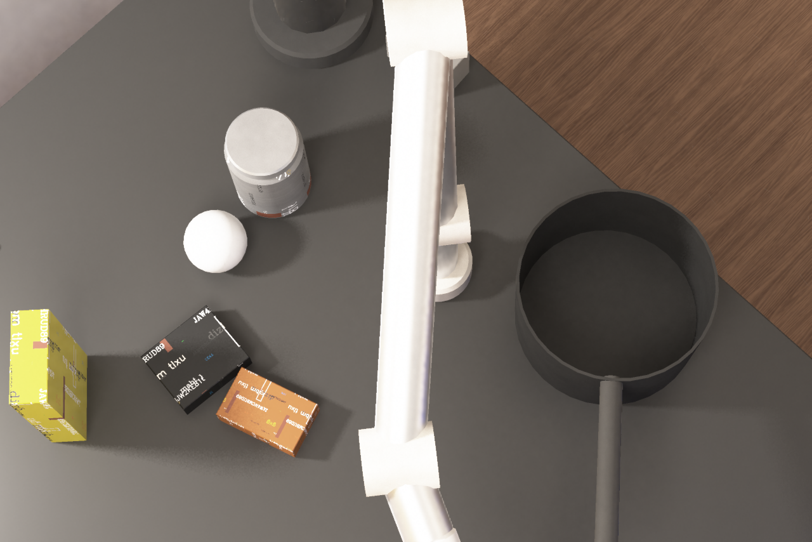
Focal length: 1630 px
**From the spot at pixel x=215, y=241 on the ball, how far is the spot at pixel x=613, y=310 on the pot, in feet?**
1.4

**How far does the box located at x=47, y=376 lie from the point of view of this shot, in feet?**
5.1

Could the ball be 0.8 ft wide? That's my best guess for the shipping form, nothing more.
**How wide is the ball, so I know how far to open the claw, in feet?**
0.2

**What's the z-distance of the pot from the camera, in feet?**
5.7

